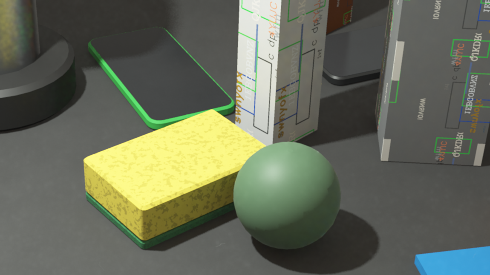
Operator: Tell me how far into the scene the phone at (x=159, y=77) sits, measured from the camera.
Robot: 804 mm
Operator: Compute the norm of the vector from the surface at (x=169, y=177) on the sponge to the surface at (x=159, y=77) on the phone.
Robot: 177 mm
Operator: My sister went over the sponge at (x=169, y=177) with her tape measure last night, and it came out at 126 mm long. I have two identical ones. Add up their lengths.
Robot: 252 mm
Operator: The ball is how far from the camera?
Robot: 636 mm
